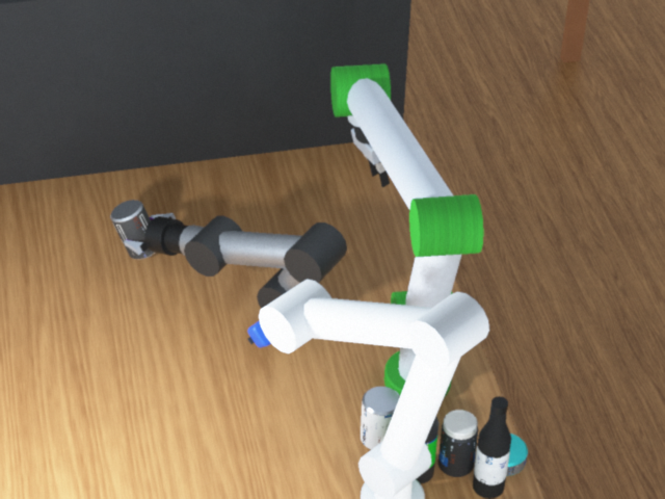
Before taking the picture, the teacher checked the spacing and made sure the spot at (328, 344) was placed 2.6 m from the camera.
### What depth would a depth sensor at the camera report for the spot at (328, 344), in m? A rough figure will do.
2.6 m

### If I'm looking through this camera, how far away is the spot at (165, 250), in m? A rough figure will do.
approximately 2.6 m

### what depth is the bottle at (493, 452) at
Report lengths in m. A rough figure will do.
approximately 2.3 m

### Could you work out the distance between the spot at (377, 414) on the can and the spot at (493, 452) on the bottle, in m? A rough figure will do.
approximately 0.2 m

